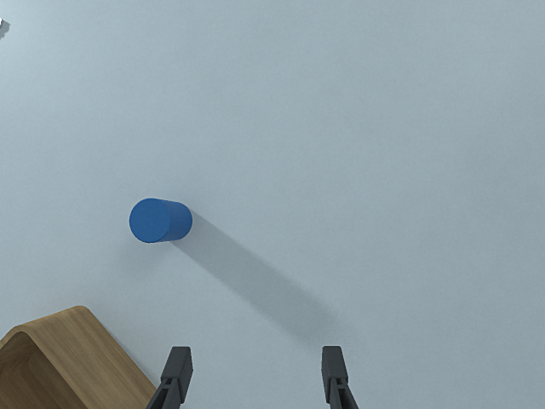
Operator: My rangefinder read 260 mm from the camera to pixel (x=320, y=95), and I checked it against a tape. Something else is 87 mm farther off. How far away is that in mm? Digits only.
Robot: 347
